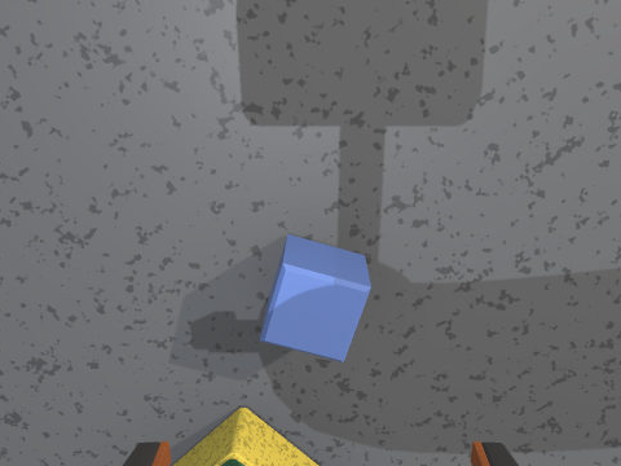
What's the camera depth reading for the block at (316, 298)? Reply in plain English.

Maybe 17.5 cm.

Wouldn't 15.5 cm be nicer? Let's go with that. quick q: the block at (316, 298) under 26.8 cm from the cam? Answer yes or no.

Yes.

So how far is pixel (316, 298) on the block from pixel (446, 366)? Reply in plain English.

About 7.7 cm.

